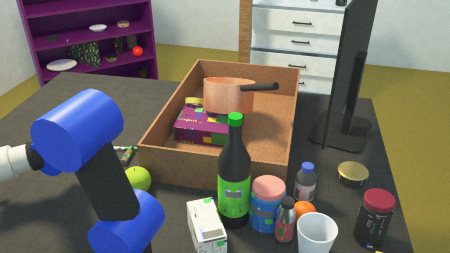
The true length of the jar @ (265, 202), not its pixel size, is 0.138 m.
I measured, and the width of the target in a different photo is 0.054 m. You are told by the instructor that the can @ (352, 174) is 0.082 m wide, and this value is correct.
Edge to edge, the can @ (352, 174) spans 0.082 m.
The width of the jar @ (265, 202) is 0.07 m.
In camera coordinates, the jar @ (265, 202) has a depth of 0.883 m.
